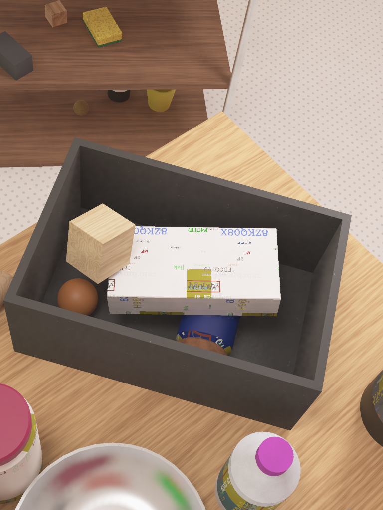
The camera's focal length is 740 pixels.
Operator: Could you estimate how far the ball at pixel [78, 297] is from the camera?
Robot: 76.9 cm
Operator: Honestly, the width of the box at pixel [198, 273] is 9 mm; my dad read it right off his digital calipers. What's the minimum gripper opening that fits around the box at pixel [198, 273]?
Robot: 9 mm can't be right. It looks like about 9 cm.
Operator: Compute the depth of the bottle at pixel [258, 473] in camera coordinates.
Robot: 62.9 cm
